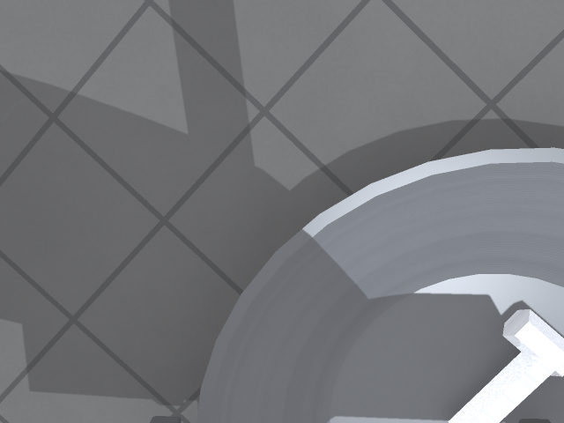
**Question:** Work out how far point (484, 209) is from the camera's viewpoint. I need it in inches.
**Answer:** 5.1 inches

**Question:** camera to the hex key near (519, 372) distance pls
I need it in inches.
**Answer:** 5.5 inches

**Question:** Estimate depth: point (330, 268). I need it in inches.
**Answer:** 5.3 inches

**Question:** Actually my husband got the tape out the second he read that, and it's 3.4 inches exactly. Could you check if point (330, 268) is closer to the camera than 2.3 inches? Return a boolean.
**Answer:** false

